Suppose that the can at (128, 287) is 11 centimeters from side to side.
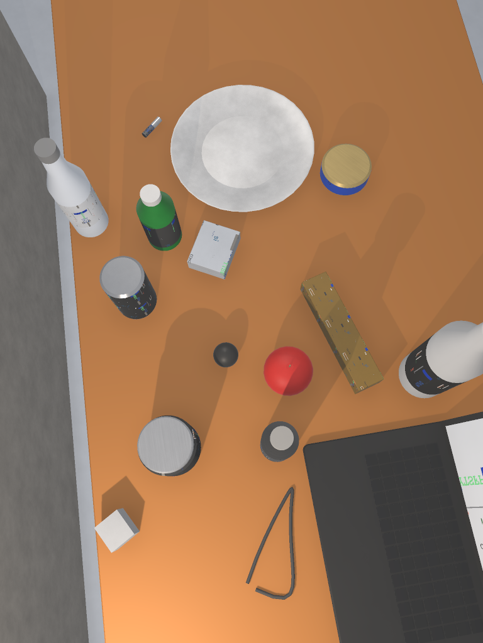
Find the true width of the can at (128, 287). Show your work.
Actual size = 11.0 cm (as stated)
So the width is 11.0 cm.
